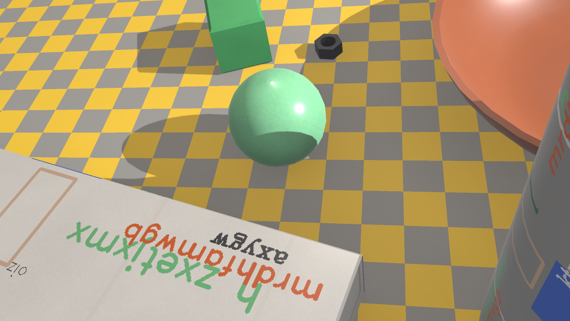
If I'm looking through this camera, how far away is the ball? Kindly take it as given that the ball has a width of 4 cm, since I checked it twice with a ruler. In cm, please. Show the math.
Physical size = 4.0 cm (from the question)
Opposite edges: (242, 152), (311, 83)
Size in the image = sqrt((311 - 242)**2 + (152 - 83)**2) = 98 px
Focal length ~ 510 px
Depth = focal length * physical size / size in the image = 510 * 4.0 / 98 = 20.8 cm
